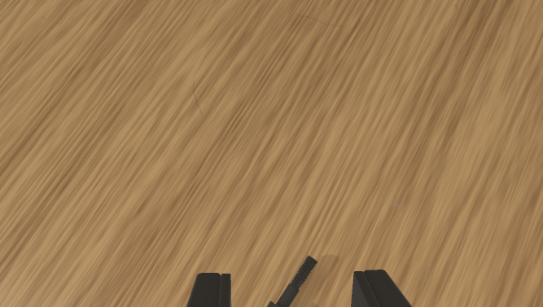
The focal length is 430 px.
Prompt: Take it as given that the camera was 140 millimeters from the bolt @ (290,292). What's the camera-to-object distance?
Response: 140 millimeters

